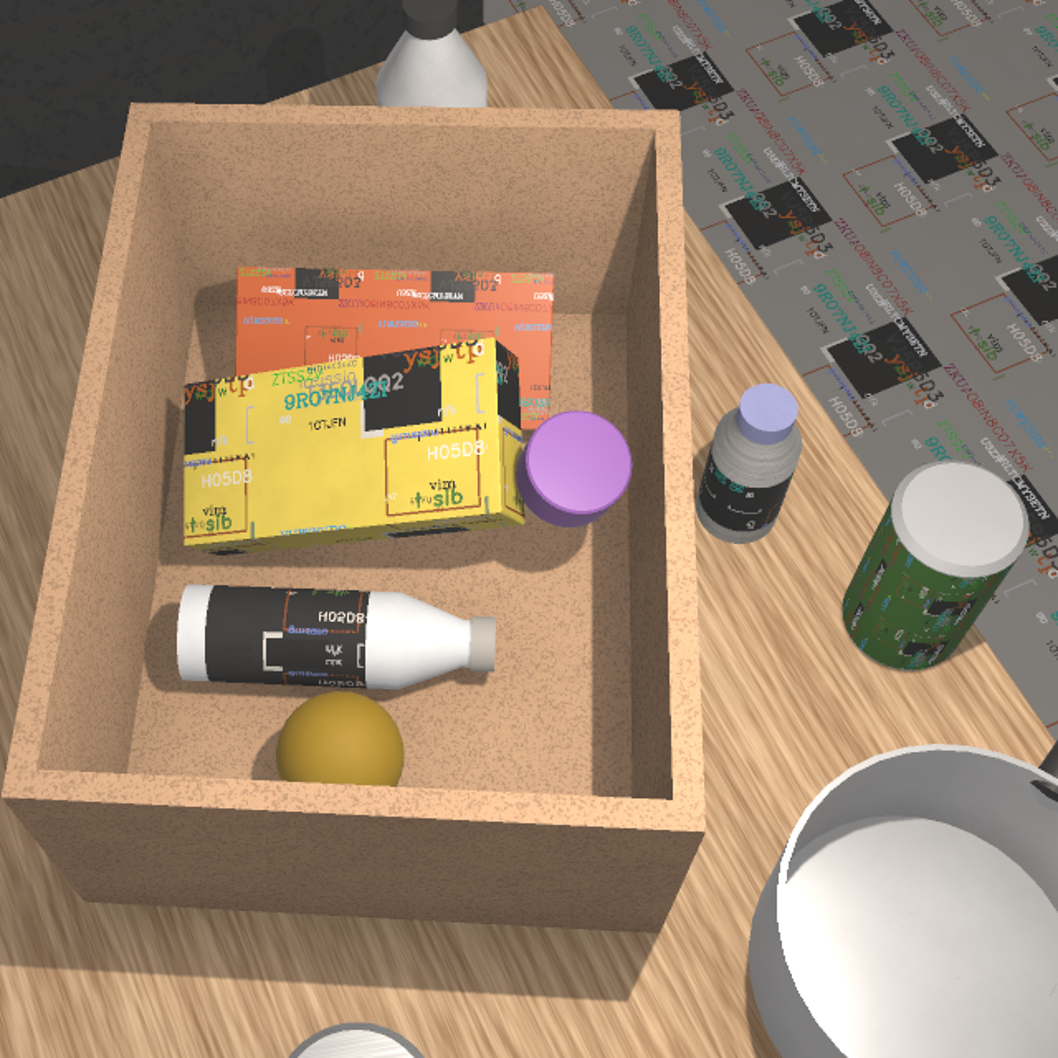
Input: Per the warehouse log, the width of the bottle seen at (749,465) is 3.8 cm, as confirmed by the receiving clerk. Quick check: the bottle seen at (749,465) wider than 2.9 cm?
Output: Yes.
